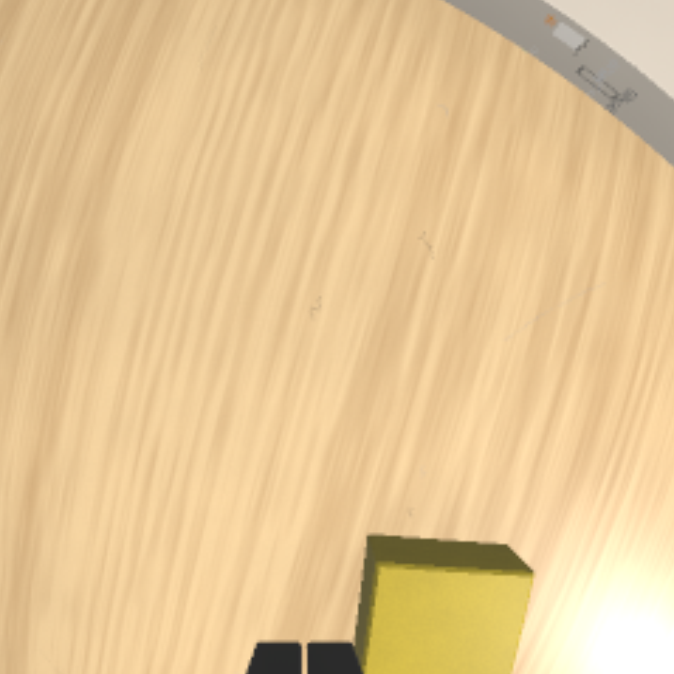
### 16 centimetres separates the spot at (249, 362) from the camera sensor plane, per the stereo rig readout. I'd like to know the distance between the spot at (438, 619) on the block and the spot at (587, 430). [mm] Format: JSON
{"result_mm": 72}

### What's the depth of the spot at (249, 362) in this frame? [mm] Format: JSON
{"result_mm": 160}

